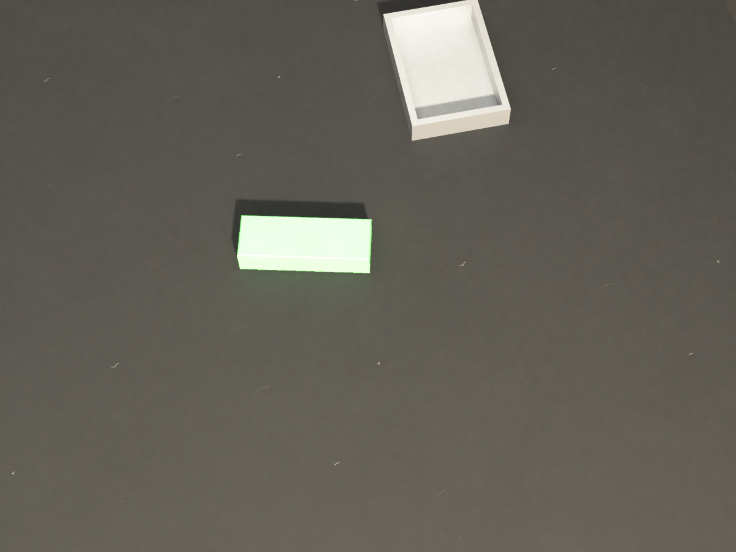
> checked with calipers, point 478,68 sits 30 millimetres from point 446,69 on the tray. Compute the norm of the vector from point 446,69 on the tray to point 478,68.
The vector from point 446,69 on the tray to point 478,68 has a length of 30 millimetres.
